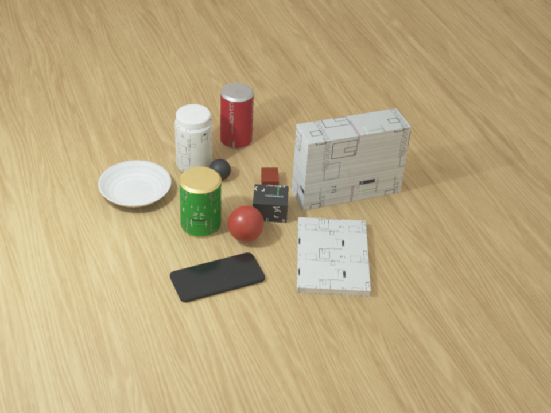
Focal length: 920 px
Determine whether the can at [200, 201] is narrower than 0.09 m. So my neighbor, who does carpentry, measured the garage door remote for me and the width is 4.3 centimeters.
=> yes
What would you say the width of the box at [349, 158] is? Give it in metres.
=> about 0.21 m
